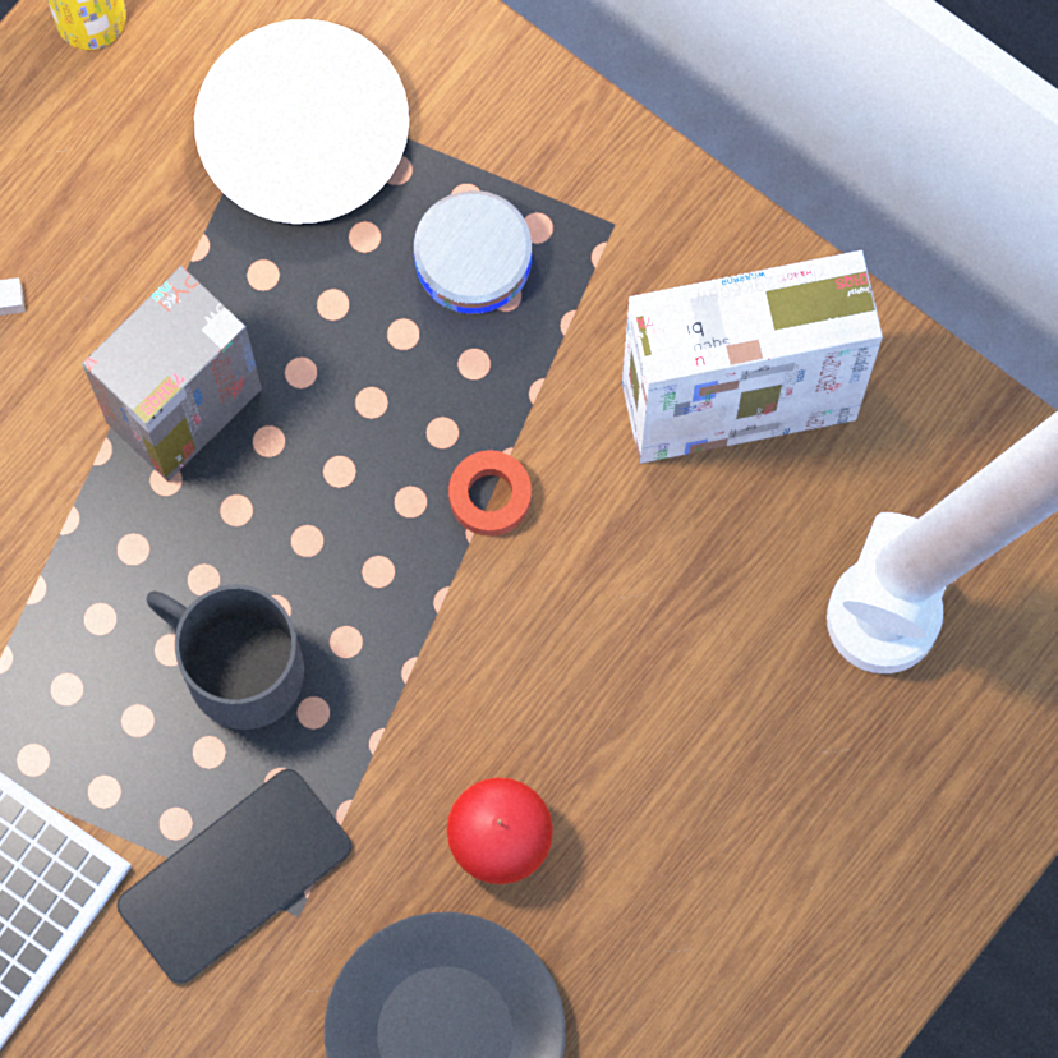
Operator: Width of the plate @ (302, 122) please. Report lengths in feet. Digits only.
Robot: 0.5
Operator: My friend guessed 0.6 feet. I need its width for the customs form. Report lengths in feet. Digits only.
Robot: 0.5
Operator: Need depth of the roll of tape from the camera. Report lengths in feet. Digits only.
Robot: 9
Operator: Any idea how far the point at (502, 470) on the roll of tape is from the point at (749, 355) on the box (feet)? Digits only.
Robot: 0.8
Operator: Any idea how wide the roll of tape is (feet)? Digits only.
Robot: 0.2
